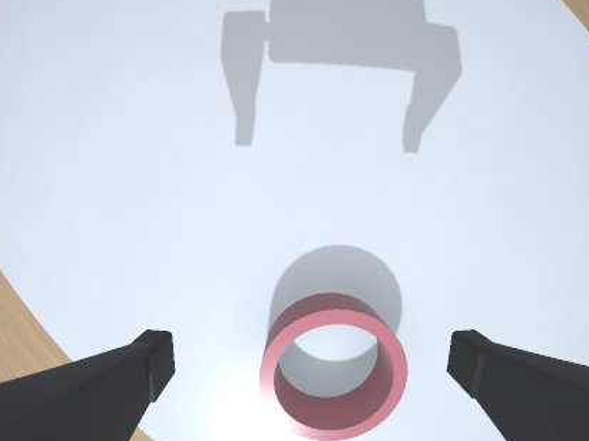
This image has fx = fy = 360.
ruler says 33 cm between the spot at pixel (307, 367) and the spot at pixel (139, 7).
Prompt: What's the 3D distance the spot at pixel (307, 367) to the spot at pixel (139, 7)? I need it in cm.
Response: 33 cm.

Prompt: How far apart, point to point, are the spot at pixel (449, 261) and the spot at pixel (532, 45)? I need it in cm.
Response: 21.8 cm.

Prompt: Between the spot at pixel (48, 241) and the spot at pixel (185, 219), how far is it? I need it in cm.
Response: 13.1 cm.

